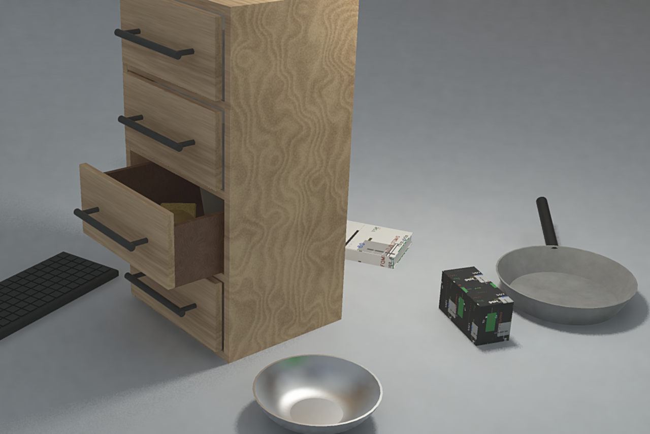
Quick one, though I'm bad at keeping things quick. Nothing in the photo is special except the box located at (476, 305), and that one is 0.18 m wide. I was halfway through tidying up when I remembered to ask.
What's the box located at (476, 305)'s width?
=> 0.18 m
